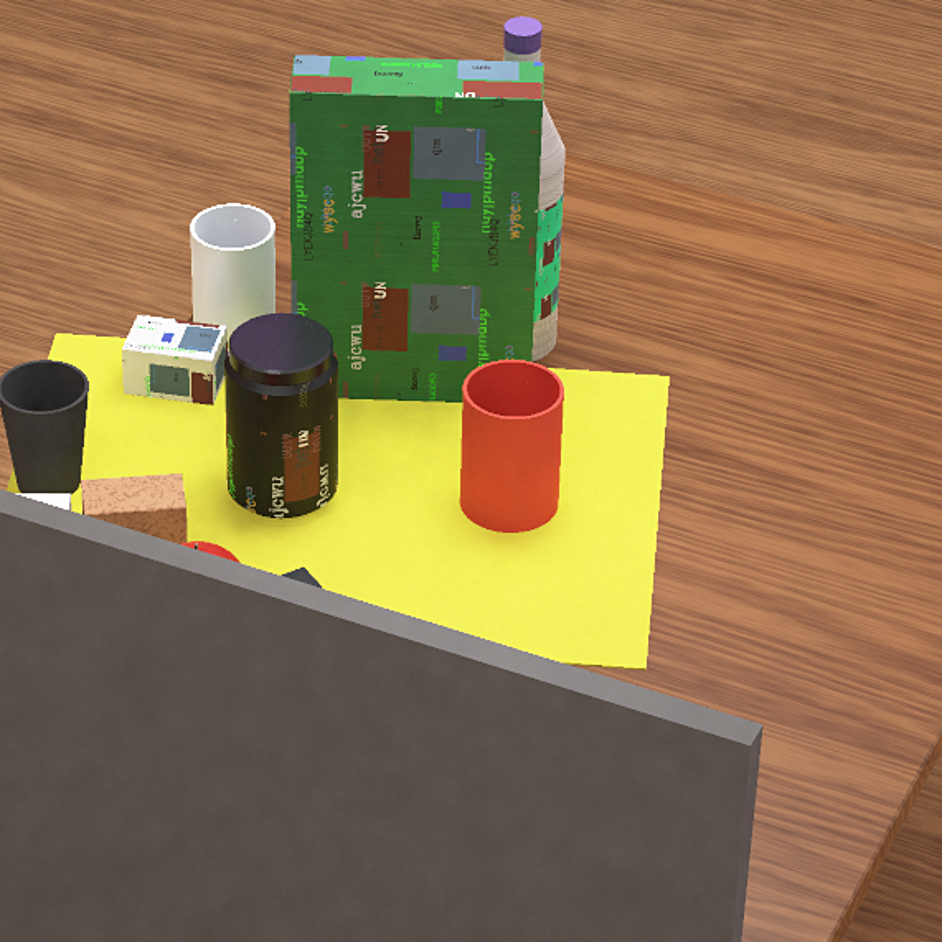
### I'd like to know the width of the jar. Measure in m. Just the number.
0.09

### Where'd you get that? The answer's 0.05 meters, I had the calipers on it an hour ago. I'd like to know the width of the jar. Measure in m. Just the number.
0.05

